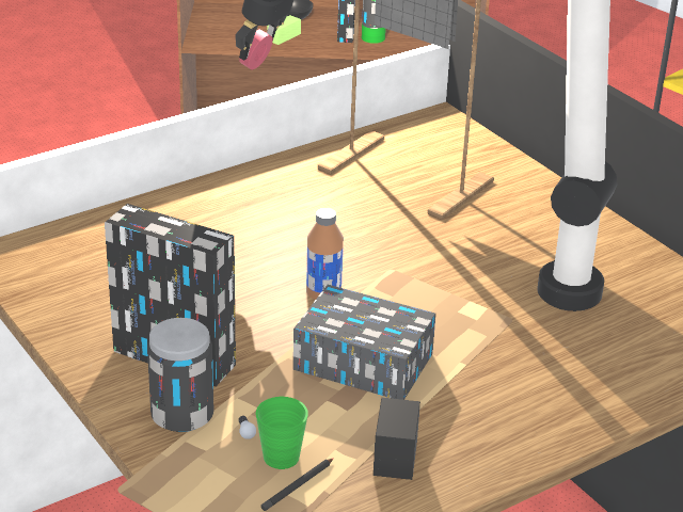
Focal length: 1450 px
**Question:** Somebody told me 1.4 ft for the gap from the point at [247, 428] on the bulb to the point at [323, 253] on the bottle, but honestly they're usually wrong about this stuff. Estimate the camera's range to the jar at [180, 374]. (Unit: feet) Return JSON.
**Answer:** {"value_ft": 6.2}

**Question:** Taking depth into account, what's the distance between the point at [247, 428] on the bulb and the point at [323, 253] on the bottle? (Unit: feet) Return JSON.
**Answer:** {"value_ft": 1.1}

